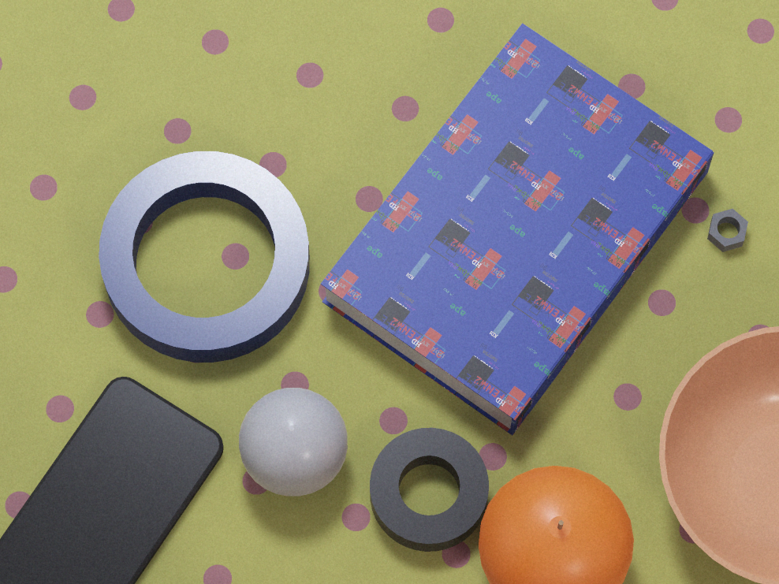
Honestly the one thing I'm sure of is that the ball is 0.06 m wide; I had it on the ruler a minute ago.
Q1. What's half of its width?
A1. It works out to 0.03 m.

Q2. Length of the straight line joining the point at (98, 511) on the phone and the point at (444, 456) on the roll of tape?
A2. The 3D distance between the point at (98, 511) on the phone and the point at (444, 456) on the roll of tape comes to 0.2 m.

